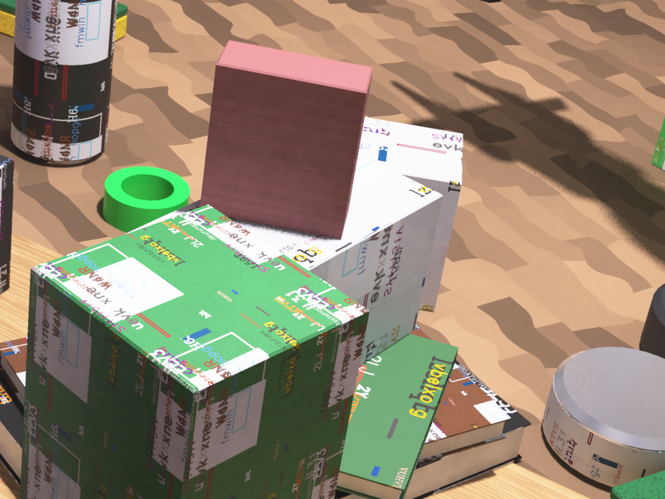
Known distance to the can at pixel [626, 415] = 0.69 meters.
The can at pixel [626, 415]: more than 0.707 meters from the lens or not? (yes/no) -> No.
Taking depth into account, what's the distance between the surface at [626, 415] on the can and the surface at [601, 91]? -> 0.441 meters.
